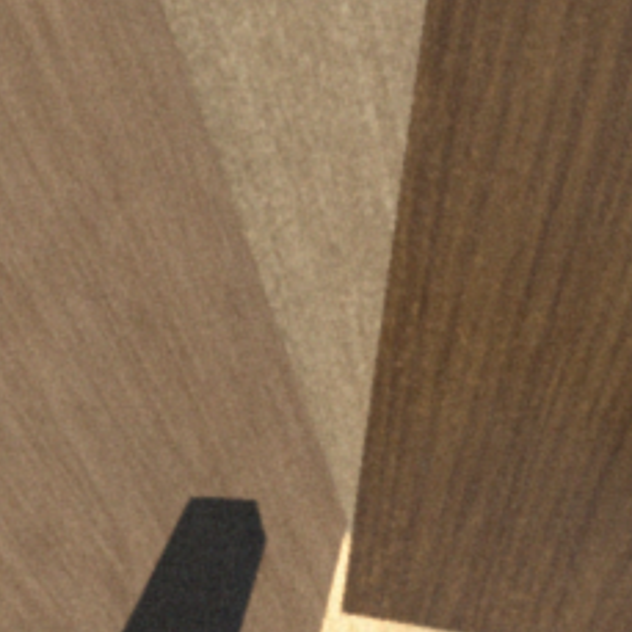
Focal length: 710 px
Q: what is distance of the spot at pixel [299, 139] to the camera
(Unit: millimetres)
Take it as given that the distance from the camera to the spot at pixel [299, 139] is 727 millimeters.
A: 727
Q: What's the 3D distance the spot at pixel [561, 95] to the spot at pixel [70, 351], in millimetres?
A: 449
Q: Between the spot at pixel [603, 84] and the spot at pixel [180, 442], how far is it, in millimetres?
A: 547
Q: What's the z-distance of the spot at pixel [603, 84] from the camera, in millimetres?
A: 82
